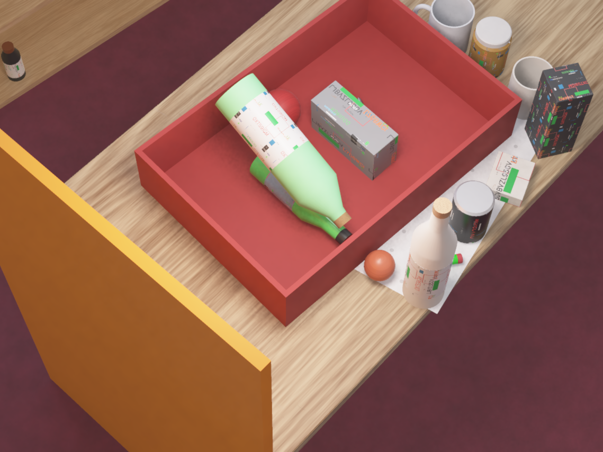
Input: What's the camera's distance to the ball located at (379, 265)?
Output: 2.11 m.
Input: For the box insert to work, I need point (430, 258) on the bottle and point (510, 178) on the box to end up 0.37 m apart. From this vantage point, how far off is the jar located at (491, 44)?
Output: 2.28 m.
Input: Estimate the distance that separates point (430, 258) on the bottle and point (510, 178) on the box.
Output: 0.35 m.
